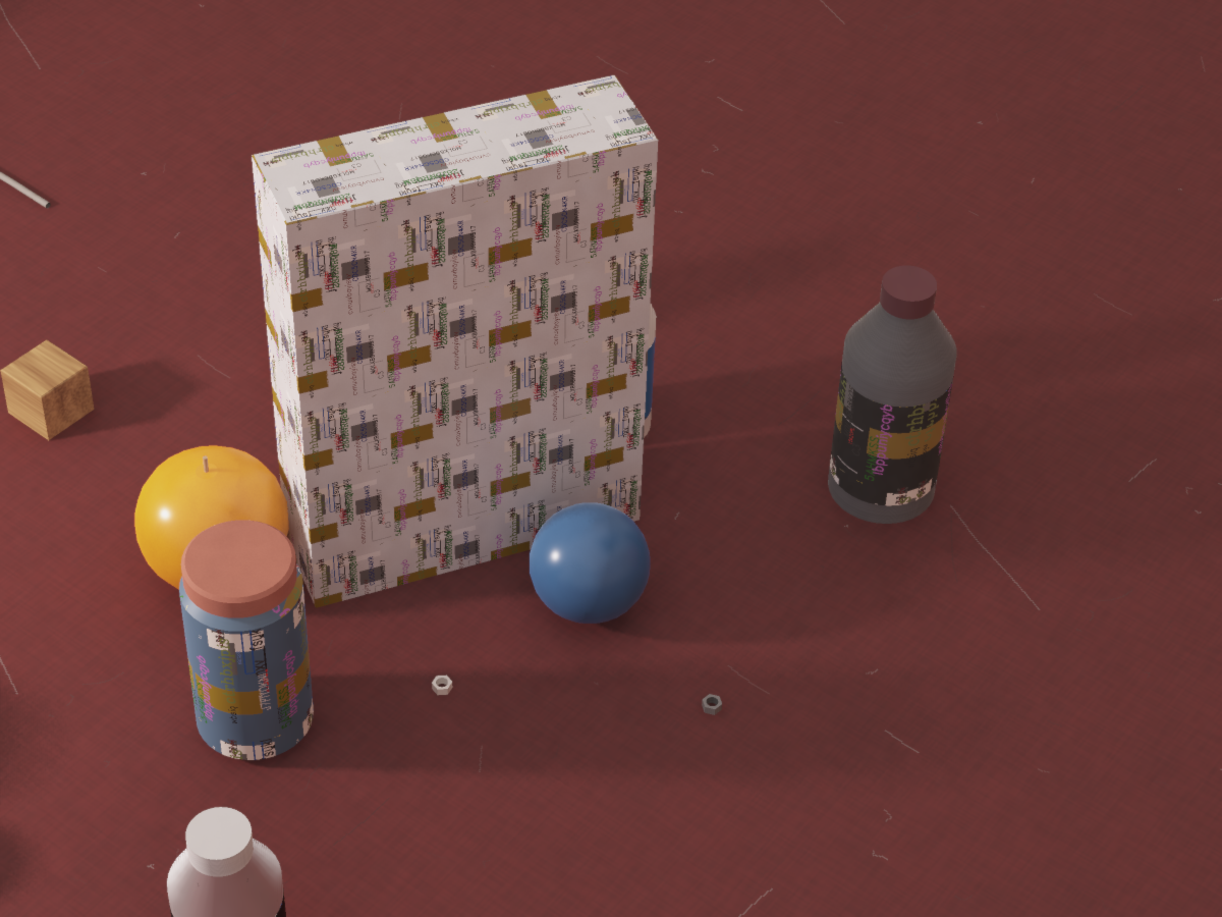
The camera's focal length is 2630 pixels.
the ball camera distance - 1.41 meters
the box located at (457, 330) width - 0.21 meters
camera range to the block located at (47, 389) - 1.53 meters
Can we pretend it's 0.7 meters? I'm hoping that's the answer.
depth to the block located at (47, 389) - 1.53 meters
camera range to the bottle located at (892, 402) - 1.45 meters
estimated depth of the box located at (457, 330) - 1.36 meters
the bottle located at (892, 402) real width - 0.06 meters
